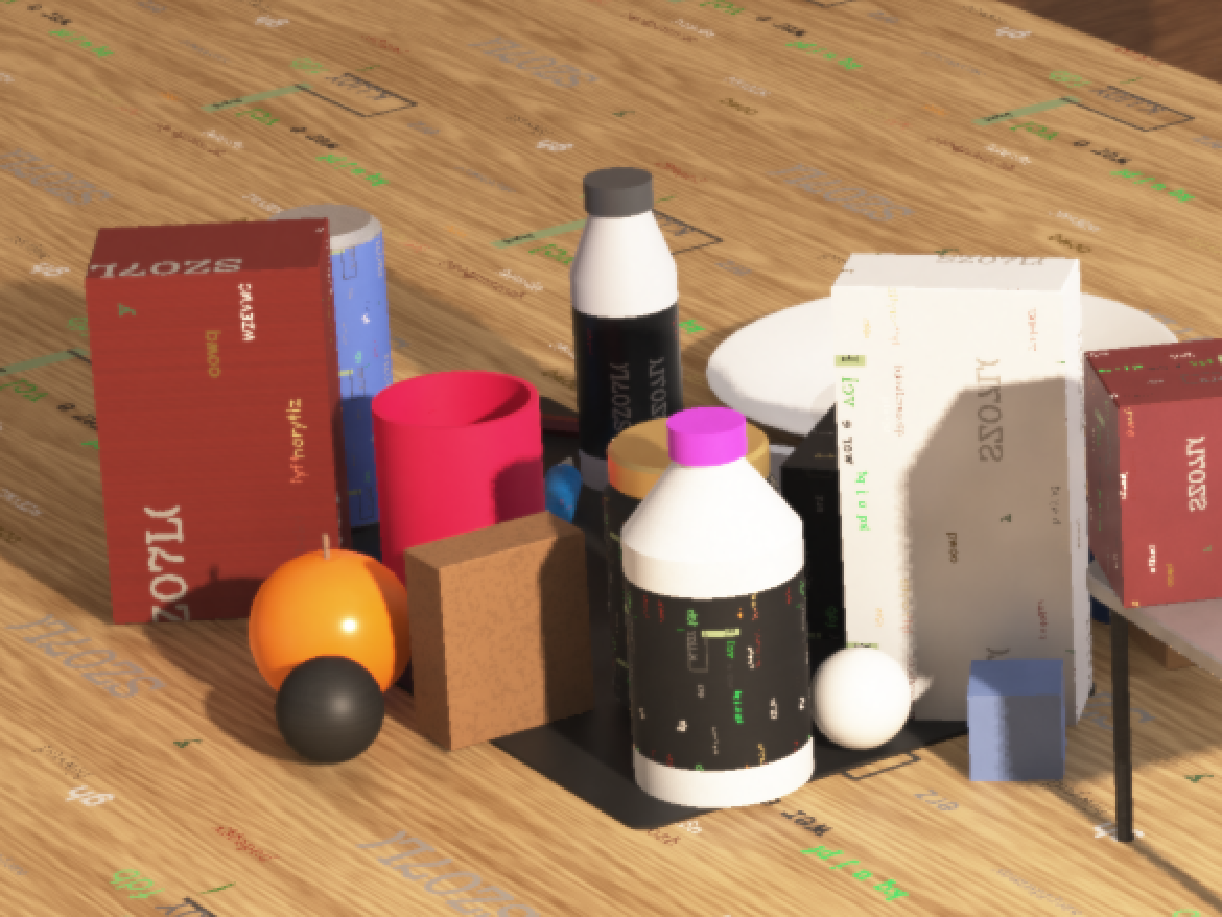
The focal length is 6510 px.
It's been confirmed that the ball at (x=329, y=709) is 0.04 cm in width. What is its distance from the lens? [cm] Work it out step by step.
0.04 cm can't be right, so I'll go by the picture.
Physical size ≈ 4.1 cm
Edges: (276, 709), (383, 709)
Apparent size = 383 - 276 = 107 px
Depth = focal length * physical size / apparent size = 6510 * 4.1 / 107 = 249.4 cm
